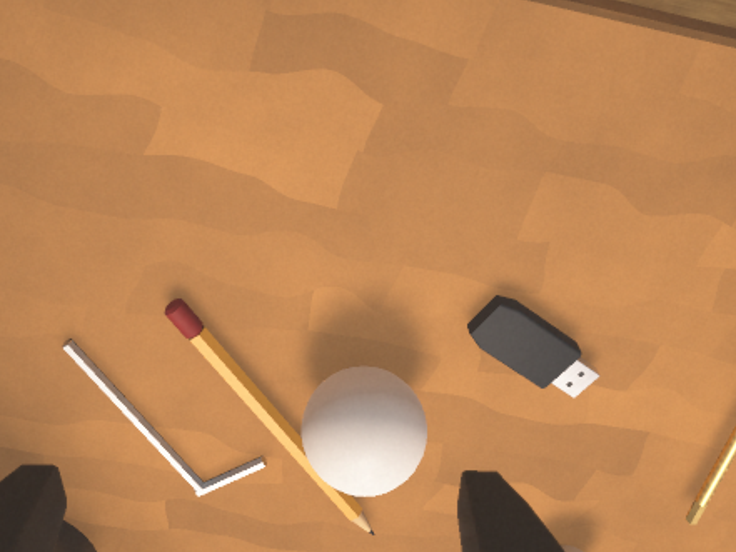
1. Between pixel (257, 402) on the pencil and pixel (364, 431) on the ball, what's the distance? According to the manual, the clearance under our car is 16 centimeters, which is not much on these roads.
Approximately 4.6 centimeters.
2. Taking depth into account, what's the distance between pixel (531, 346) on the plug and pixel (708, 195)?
Approximately 6.9 centimeters.
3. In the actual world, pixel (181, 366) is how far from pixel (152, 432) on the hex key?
Approximately 2.9 centimeters.
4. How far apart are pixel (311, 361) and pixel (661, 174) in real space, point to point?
Approximately 12.3 centimeters.
